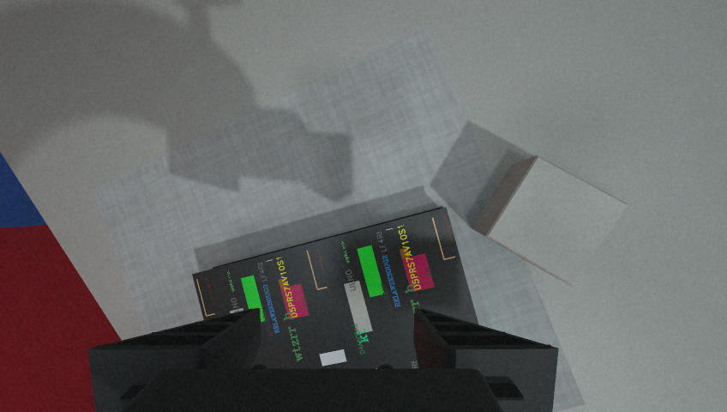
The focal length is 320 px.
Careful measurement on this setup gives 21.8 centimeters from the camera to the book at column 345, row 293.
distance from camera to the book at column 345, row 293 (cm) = 21.8
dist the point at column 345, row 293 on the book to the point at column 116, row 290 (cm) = 21
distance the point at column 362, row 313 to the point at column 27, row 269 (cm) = 65.9
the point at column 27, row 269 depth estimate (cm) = 54.7
